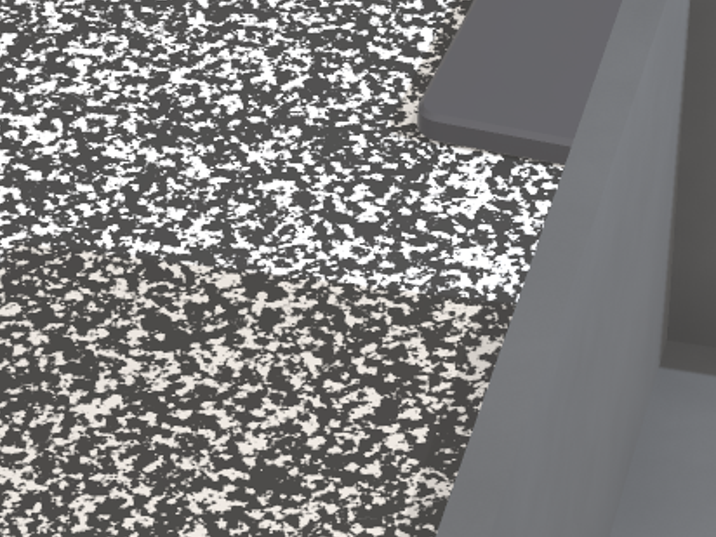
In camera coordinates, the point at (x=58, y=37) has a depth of 1380 mm.
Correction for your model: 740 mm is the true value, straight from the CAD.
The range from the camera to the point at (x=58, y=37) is 740 mm.
